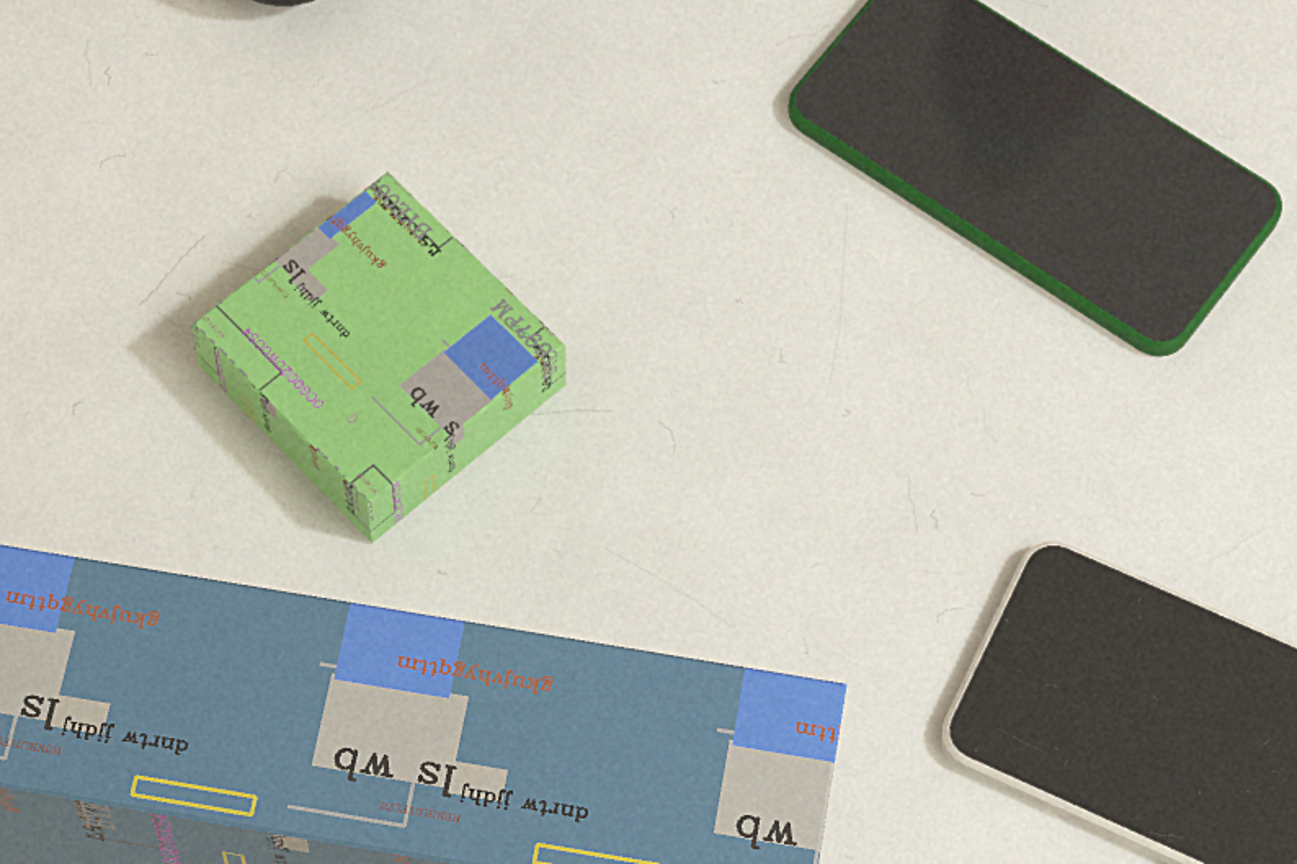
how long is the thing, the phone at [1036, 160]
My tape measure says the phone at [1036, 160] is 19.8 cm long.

19.8 cm

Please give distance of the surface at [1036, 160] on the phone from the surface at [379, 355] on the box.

29.2 cm

